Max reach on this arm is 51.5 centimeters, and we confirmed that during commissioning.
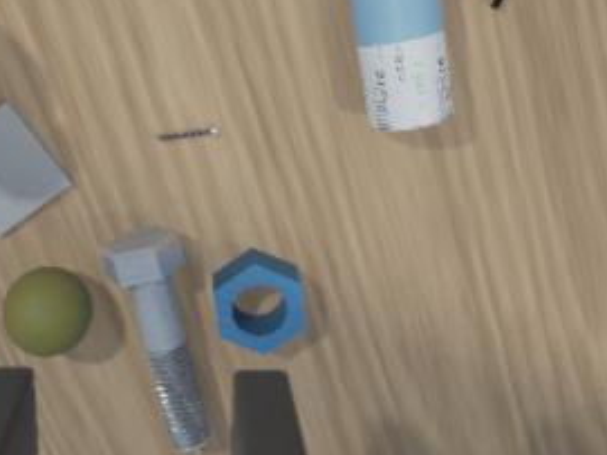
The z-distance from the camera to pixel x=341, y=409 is 35.3 centimeters.
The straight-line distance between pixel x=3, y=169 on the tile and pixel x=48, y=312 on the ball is 6.7 centimeters.
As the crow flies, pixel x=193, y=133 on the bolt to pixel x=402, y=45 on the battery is 9.3 centimeters.
